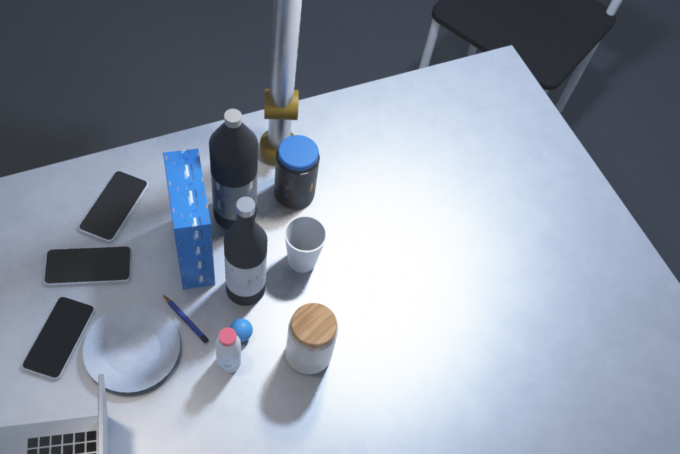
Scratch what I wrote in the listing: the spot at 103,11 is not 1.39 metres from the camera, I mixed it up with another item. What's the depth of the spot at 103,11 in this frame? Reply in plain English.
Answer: The distance between the lens and the spot at 103,11 is 2.73 metres.
